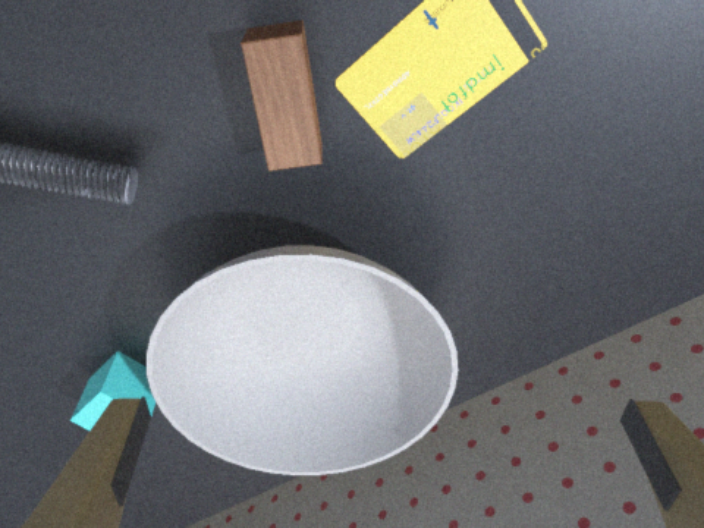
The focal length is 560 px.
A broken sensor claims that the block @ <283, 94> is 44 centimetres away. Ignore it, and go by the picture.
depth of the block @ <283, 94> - 24.6 centimetres.
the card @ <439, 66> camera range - 26.9 centimetres.
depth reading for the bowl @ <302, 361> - 37.1 centimetres.
